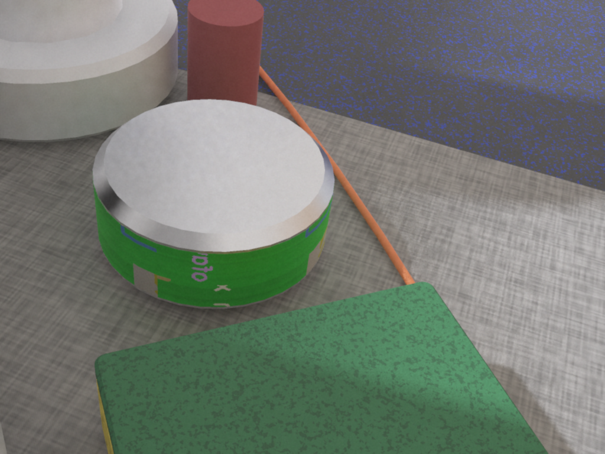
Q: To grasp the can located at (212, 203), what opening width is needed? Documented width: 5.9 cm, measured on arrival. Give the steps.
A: Actual span ≈ 5.9 cm, as given
There's nothing to calculate: the width is 5.9 cm.
